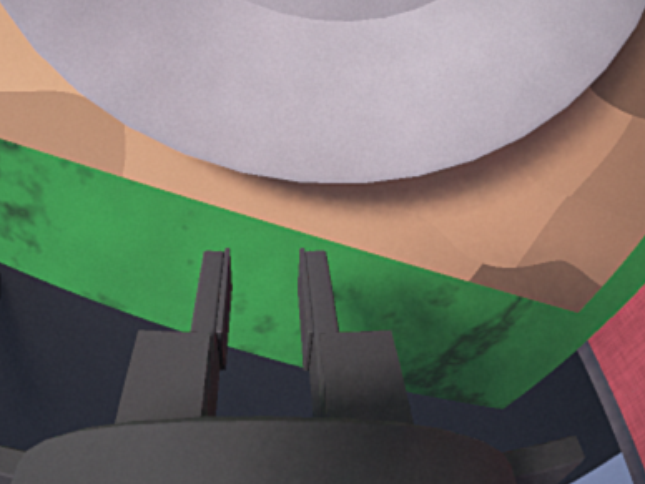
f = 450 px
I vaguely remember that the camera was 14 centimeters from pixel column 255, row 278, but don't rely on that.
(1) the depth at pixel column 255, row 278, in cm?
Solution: Roughly 19 centimeters
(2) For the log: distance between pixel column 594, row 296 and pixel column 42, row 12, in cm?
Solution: Roughly 28 centimeters
